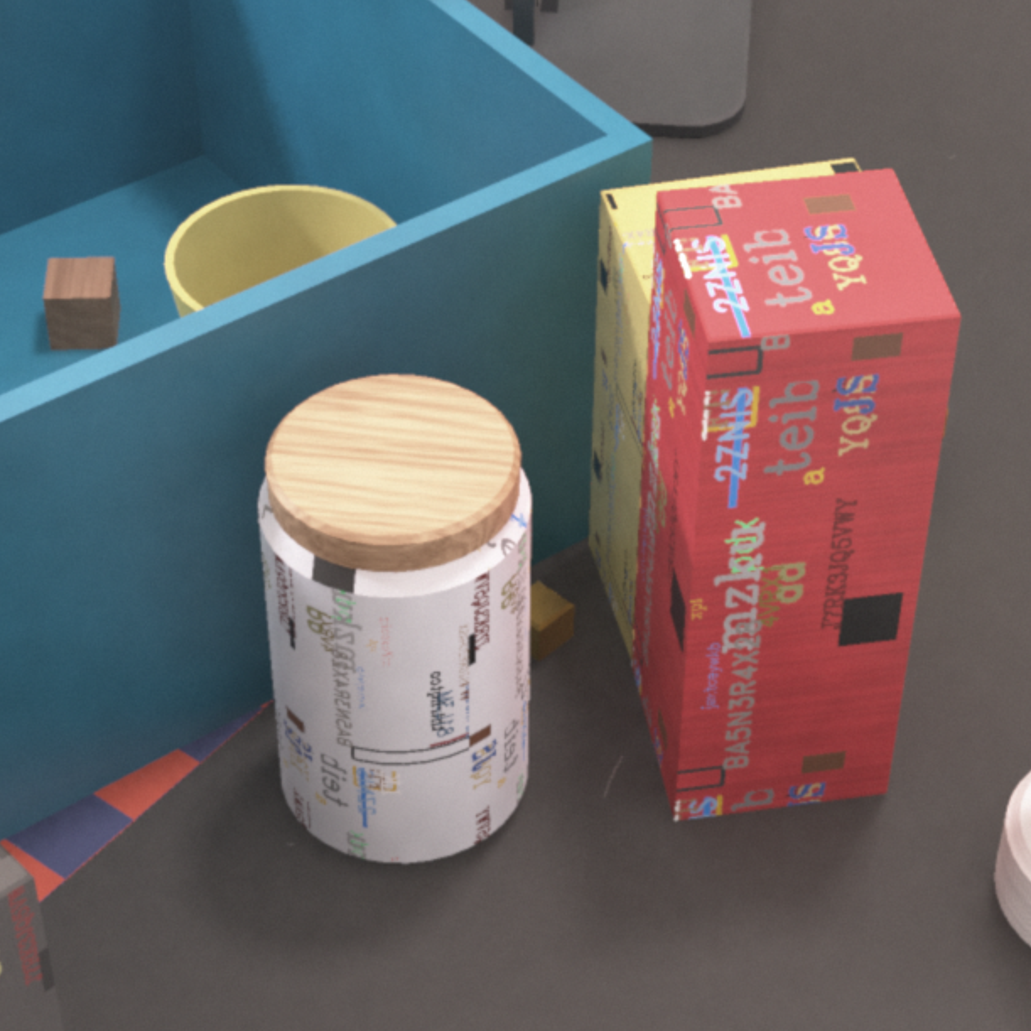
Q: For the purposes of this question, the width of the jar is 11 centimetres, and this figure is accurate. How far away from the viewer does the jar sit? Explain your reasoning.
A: True size ≈ 11.0 cm (given)
Opposite edges: (269, 618), (528, 618)
Size in the image = 528 − 269 = 259 px
Focal length ≈ 2580 px
Distance = focal length × true size / size in the image = 2580 × 11.0 / 259 = 109.6 cm
